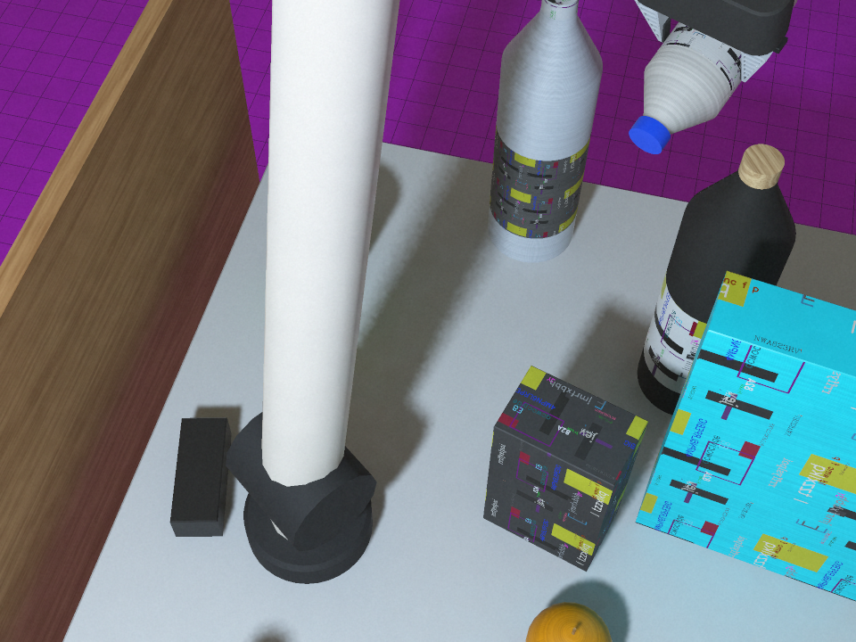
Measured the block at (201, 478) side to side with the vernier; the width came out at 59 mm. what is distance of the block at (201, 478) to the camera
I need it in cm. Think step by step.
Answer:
Physical size ≈ 5.9 cm (your figure)
Opposite edges: (176, 474), (226, 479)
Size in the image = √((226 − 176)² + (479 − 474)²) = 50 px
Focal length ≈ 1190 px
Depth = focal length × physical size ÷ size in the image = 1190 × 5.9 ÷ 50 = 140.4 cm
